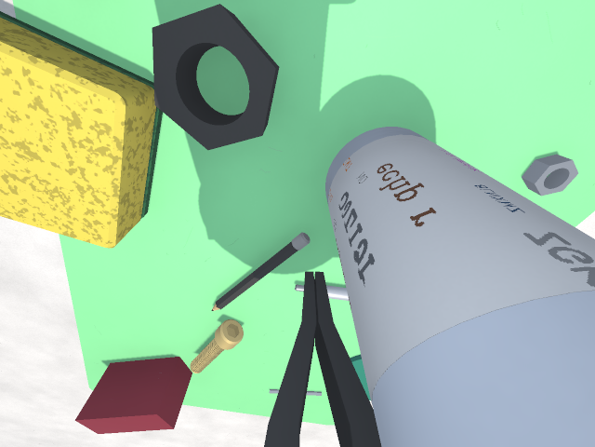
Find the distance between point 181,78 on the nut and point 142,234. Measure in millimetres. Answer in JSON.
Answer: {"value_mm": 94}
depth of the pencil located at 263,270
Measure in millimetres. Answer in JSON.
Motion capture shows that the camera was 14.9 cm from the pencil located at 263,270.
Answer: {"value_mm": 149}
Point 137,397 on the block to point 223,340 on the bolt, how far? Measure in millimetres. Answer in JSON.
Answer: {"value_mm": 94}
